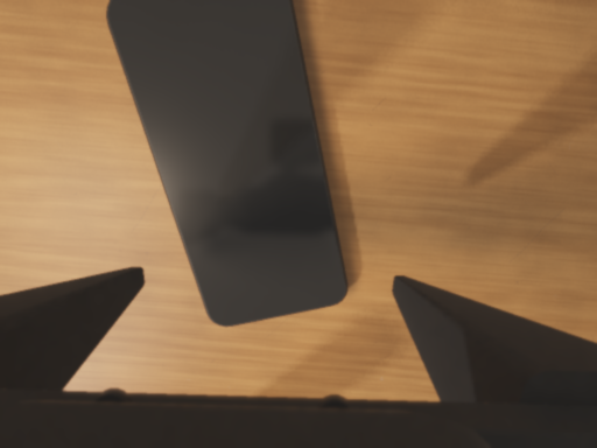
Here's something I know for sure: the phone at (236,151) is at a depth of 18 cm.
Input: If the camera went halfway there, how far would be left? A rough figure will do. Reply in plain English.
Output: Going by the figure you gave, it's 9 cm.
